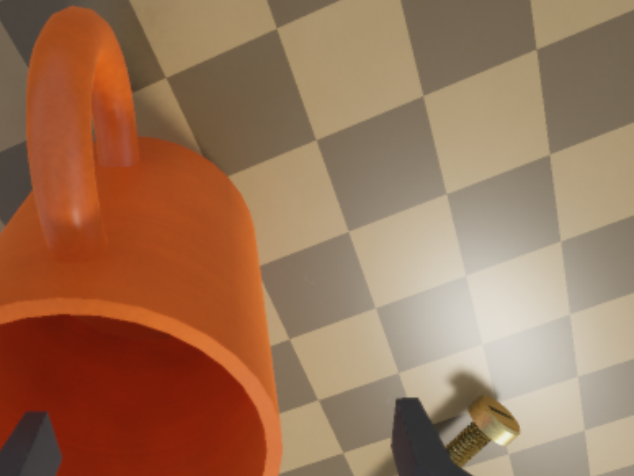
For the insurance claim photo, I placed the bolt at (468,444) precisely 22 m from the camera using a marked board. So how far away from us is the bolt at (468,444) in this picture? I think there's been a mix-up: it looks like 21.6 centimetres, not 22 m.
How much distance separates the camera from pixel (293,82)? 15.8 centimetres.
